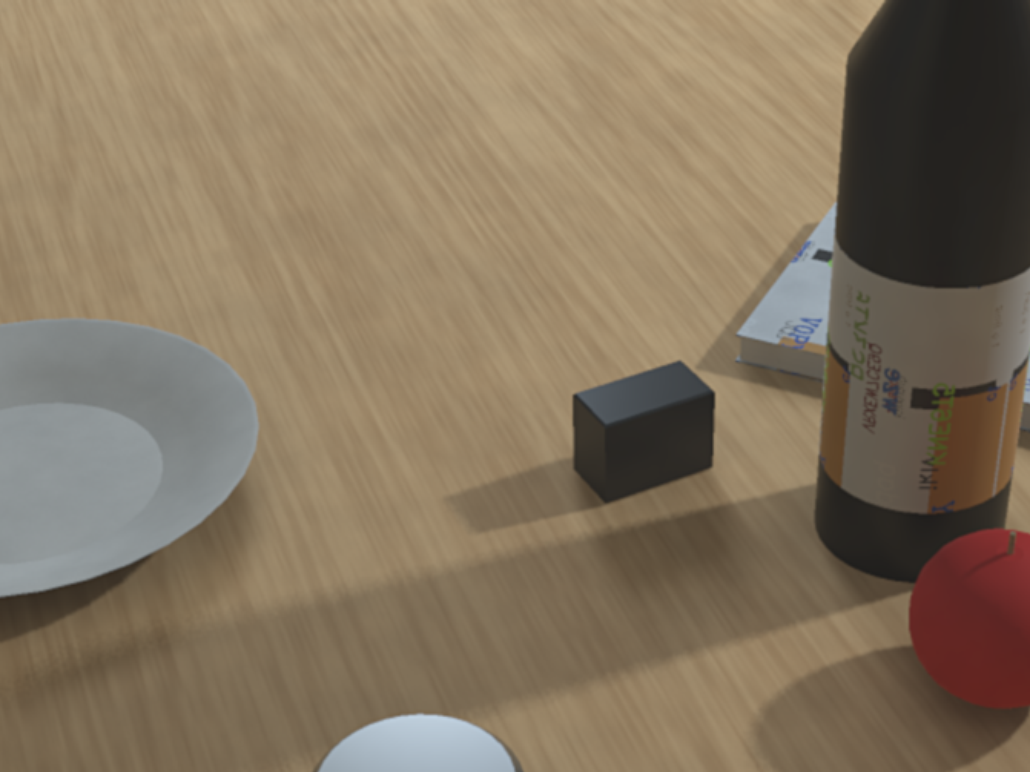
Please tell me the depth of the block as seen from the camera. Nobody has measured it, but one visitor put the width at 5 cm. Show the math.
Physical span ≈ 7.0 cm
Edge pixels: (574, 453), (714, 409)
Apparent span = √((714 − 574)² + (453 − 409)²) = 147 px
Focal length ≈ 2060 px
Depth = focal length × physical span / apparent span = 2060 × 7.0 / 147 = 98.1 cm
